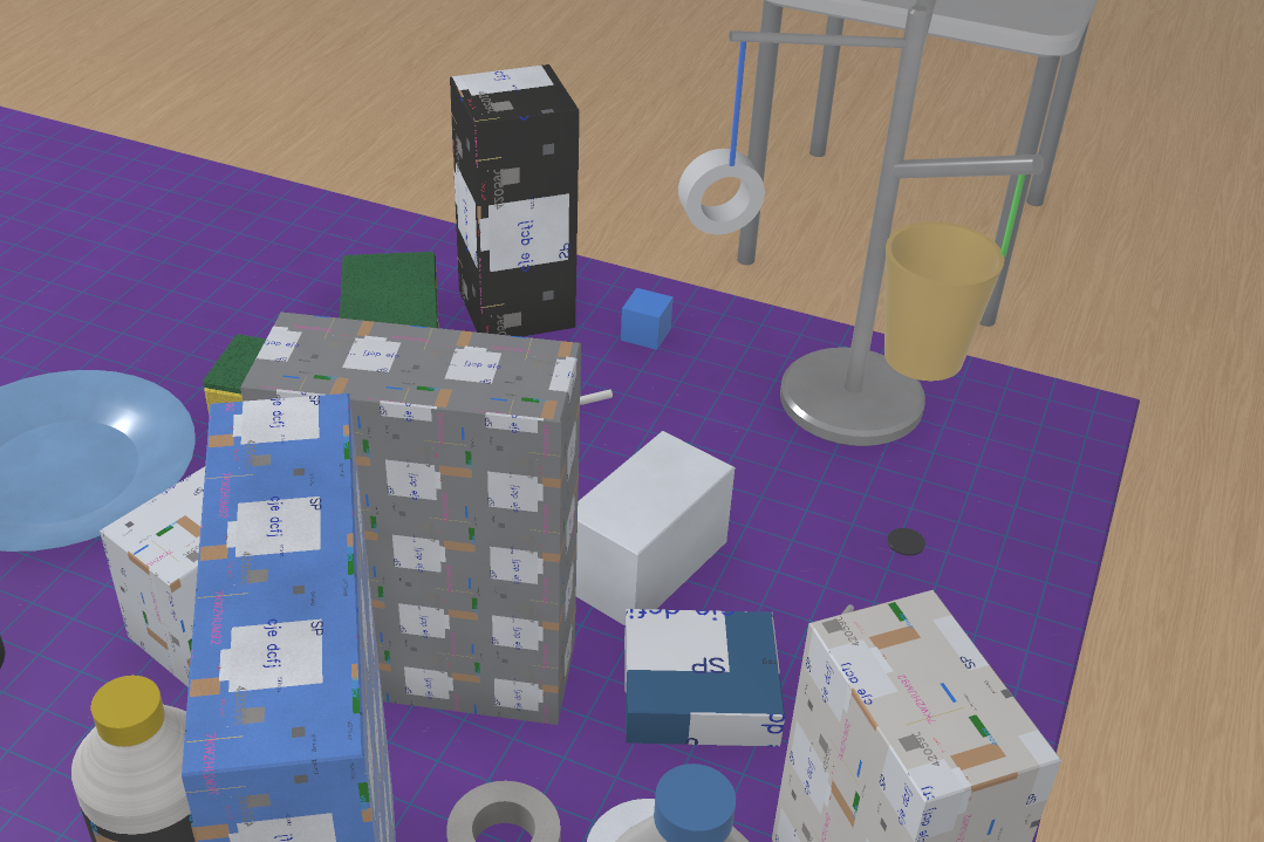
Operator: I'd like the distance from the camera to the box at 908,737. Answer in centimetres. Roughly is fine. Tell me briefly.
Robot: About 60 cm from the camera.
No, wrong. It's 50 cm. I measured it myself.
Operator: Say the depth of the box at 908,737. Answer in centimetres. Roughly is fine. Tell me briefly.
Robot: Based on your figure, 50 cm.
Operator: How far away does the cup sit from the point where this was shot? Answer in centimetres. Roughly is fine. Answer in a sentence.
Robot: The depth is 72 cm.
